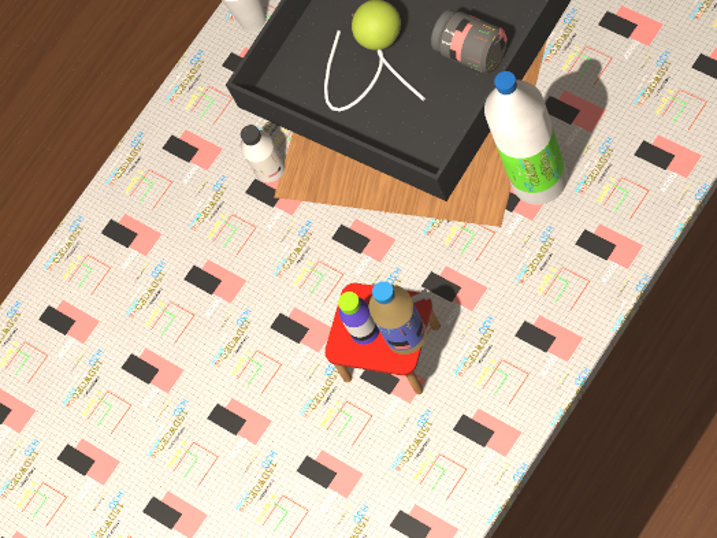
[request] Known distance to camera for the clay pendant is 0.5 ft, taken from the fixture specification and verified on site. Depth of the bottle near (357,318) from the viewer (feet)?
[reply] 10.9
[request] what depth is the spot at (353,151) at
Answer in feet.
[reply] 11.8
